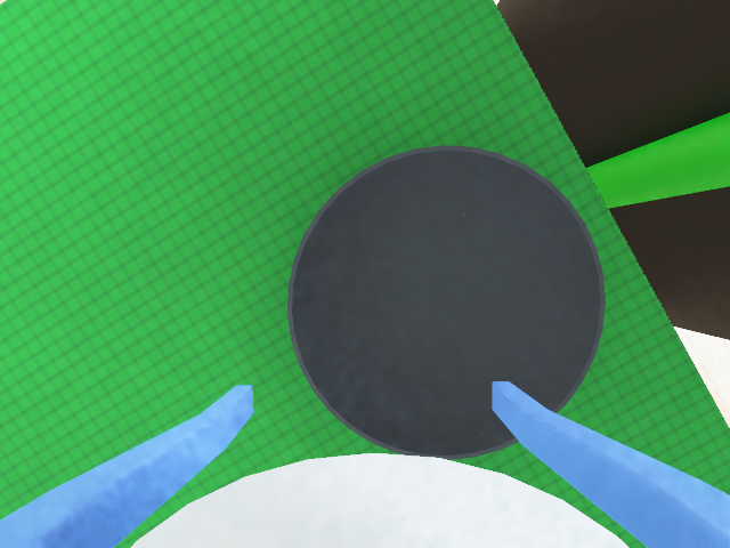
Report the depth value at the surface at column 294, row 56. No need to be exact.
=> 24 centimetres.
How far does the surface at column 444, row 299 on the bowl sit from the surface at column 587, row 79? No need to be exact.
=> 64 centimetres.
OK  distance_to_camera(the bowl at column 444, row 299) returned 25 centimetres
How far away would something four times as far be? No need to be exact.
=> 100 centimetres.
